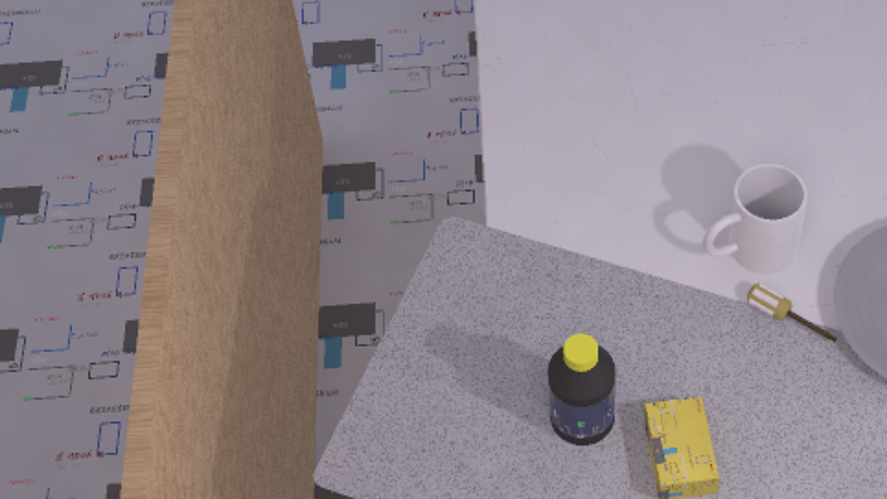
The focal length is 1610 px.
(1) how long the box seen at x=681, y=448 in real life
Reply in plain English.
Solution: I make the box seen at x=681, y=448 about 9 centimeters.
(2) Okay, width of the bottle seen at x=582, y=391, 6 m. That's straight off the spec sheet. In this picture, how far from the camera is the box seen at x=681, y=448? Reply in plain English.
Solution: I'd estimate 142 centimeters.
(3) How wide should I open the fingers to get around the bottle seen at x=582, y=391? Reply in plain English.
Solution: I think there's been a mix-up: it looks like 6 centimeters, not 6 m.
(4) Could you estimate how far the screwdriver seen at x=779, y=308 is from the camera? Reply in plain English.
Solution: Roughly 152 centimeters.
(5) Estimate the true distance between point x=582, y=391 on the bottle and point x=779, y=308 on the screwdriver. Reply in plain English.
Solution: 24 centimeters
